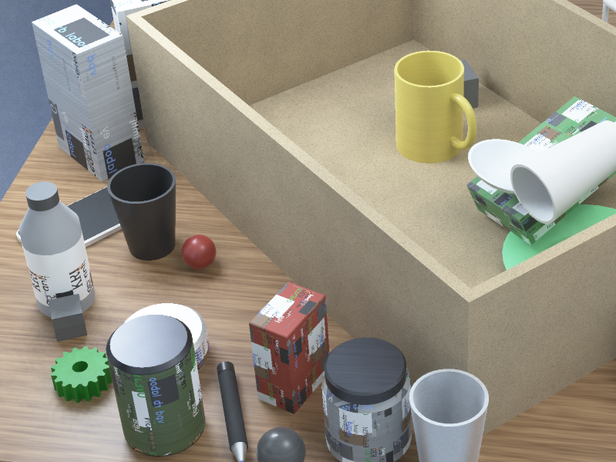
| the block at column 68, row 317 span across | 0.03 m |
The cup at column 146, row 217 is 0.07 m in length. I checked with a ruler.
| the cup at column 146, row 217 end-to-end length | 0.07 m |
